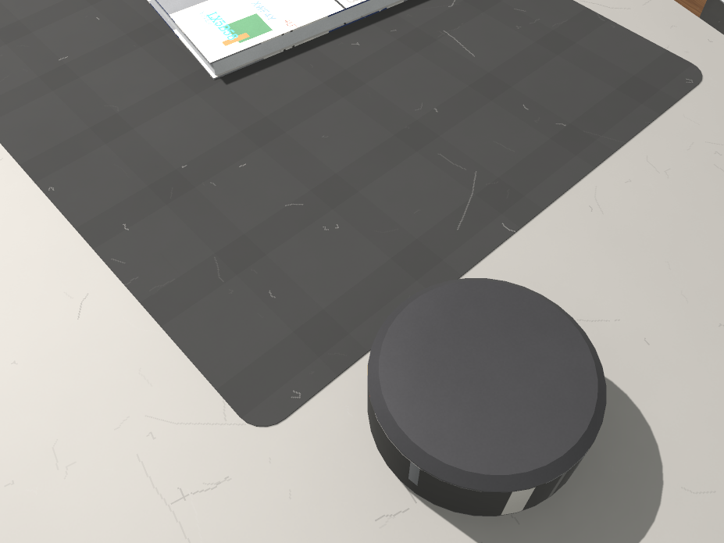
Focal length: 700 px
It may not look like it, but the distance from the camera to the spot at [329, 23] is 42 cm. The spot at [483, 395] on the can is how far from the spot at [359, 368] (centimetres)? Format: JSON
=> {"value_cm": 6.4}
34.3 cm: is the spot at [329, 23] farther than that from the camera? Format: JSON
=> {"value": true}
